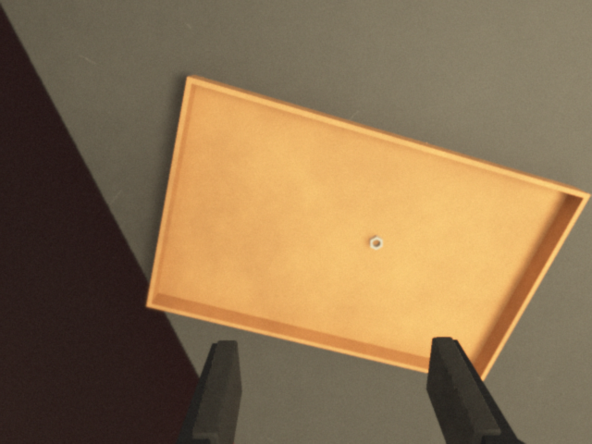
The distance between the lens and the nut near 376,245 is 34.1 cm.
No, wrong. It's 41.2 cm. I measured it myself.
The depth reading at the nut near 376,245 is 41.2 cm.
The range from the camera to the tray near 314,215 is 40.3 cm.
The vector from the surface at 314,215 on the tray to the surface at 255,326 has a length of 12.9 cm.
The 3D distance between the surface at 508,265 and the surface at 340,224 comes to 17.3 cm.
